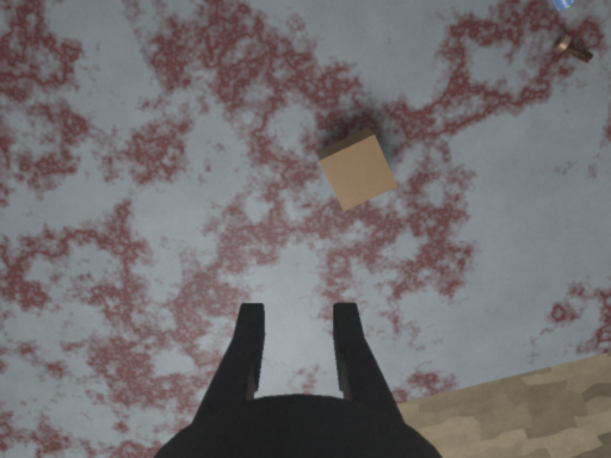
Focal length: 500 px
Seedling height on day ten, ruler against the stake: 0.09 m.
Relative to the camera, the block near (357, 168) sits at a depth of 0.38 m.
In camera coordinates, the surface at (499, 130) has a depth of 0.41 m.
